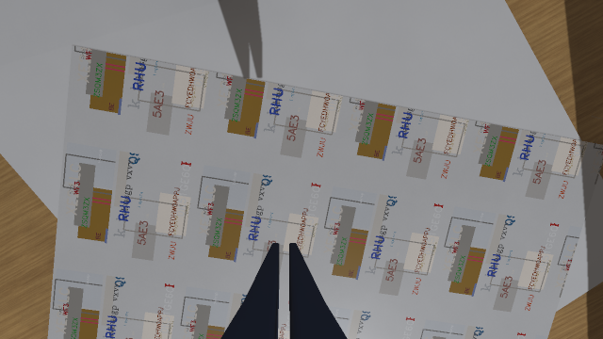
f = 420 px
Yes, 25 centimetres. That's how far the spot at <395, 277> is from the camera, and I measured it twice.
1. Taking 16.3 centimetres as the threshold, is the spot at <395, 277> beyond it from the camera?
yes
